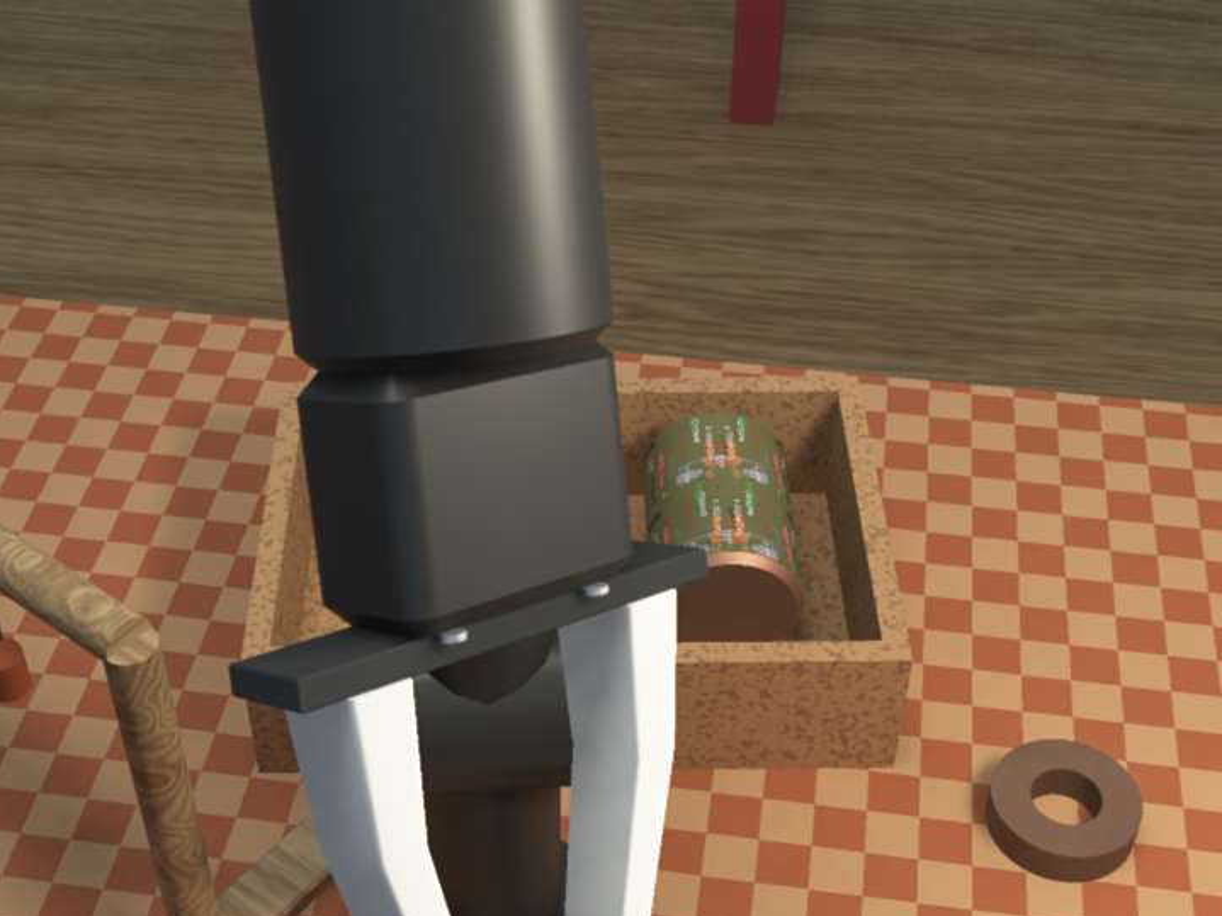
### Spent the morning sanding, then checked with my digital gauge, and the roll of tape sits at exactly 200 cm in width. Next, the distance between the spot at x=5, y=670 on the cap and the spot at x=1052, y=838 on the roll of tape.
45.5 cm

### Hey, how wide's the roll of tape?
That 200 cm doesn't fit this picture. I'd estimate 6.6 cm.

